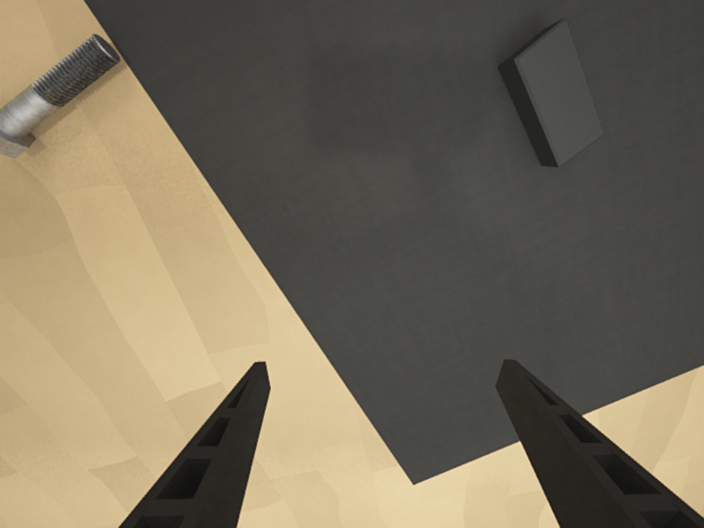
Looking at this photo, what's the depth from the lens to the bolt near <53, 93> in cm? 10.8
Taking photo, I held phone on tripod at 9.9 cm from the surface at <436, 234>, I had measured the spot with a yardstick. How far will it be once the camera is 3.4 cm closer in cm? 6.5
